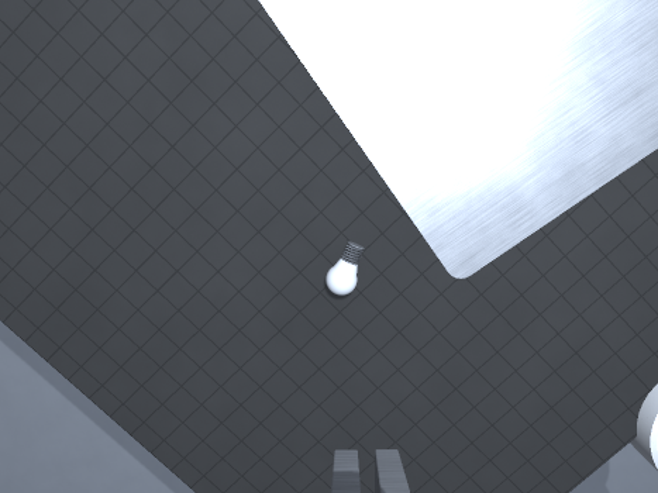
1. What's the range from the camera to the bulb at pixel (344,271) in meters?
0.361m
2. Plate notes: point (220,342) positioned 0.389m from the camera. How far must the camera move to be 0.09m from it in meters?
0.299m
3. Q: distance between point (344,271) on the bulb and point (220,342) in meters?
0.102m
